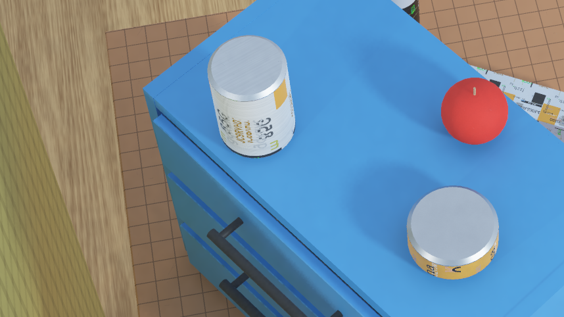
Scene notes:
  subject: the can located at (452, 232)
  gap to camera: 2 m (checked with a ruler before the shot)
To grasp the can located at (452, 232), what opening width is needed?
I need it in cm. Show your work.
Distance: about 200.0 cm (as stated)
Edges: (407, 232), (498, 232)
Size in pixels = 498 - 407 = 91 px
Focal length: about 1950 px
Actual size = distance * size in pixels / focal length = 200.0 * 91 / 1950 = 9.3 cm
